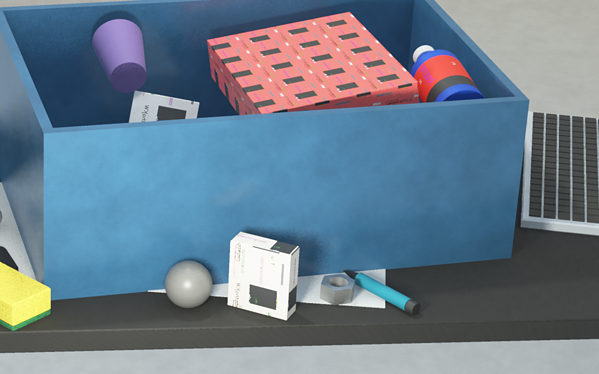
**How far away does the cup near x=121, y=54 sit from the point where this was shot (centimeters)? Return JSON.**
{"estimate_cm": 259}

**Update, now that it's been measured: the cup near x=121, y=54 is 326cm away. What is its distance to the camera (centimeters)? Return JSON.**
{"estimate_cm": 326}

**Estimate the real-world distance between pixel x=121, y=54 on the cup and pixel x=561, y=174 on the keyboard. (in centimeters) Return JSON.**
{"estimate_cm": 79}

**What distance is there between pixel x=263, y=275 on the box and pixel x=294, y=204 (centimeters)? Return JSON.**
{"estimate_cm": 14}

